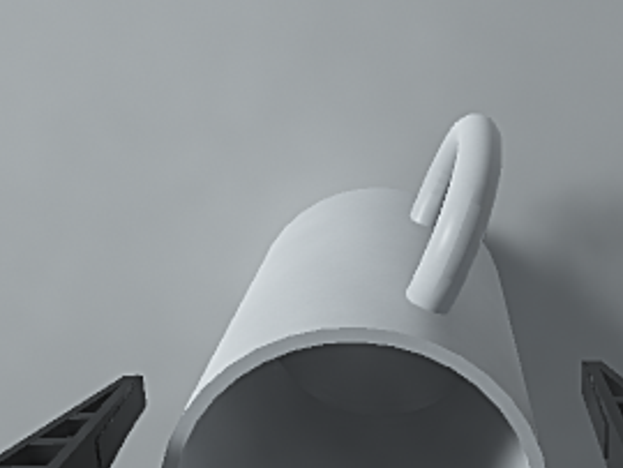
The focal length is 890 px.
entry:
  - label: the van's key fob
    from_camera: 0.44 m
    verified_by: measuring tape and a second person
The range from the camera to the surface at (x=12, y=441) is 0.307 m.
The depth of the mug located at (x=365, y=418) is 0.284 m.
